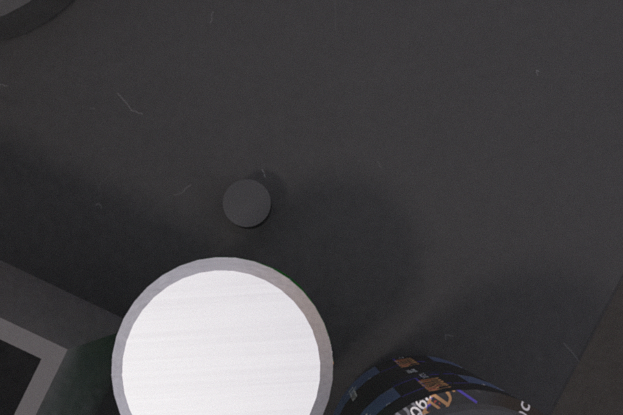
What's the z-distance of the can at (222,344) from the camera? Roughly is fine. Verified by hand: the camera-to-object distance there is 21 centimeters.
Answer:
21 centimeters
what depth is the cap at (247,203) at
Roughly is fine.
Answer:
30 centimeters
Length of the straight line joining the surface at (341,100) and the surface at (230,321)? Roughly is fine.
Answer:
13 centimeters
